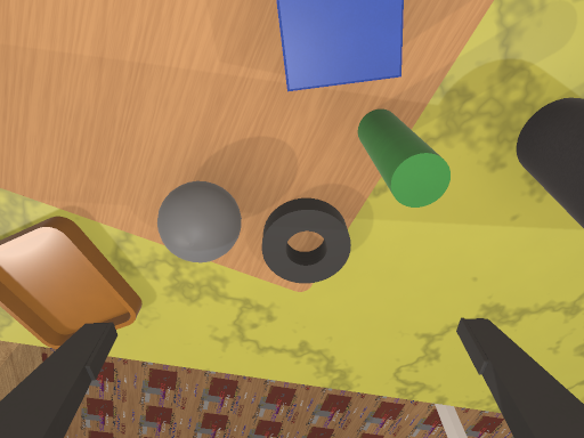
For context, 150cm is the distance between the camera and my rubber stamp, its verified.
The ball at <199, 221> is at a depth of 22cm.
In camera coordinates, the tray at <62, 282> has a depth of 31cm.
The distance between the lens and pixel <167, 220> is 23cm.
